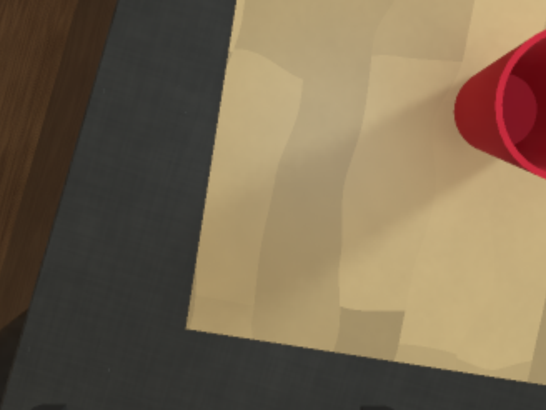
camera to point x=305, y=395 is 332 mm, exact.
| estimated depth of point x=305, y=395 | 332 mm |
